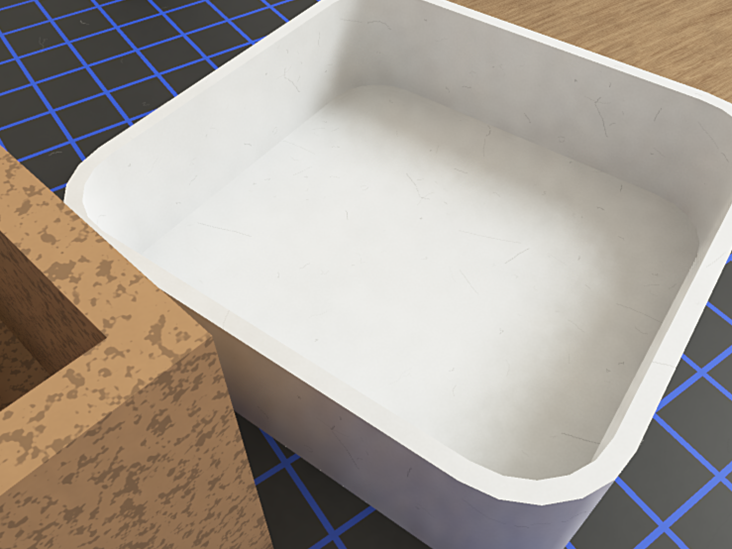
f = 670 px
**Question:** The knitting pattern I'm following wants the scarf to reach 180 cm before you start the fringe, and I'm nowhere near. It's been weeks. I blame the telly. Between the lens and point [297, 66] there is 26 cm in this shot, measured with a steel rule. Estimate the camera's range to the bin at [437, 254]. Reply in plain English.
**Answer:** That's 23.5 cm.

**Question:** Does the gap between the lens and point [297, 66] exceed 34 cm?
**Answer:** No

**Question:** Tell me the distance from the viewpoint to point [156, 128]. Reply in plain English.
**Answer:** 21.2 cm.

